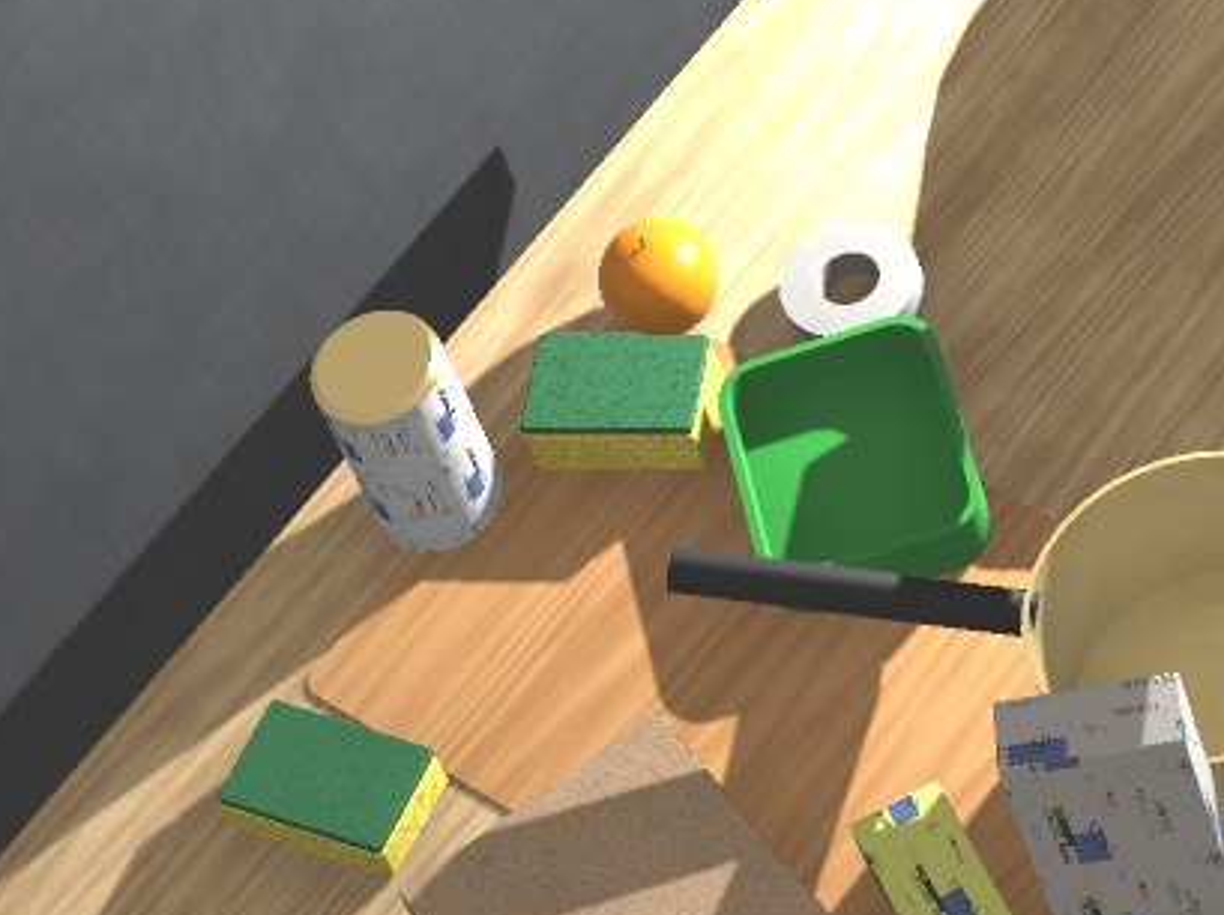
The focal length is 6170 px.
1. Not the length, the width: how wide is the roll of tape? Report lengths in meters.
About 0.07m
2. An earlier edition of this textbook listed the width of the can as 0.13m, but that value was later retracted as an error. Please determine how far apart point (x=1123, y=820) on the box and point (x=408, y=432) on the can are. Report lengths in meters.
About 0.44m
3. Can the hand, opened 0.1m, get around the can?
Yes
